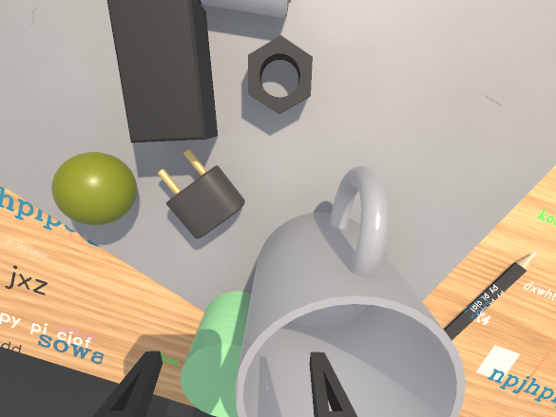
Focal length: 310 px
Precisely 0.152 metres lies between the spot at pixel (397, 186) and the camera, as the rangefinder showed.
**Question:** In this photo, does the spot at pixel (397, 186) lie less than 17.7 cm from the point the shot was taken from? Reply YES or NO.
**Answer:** YES

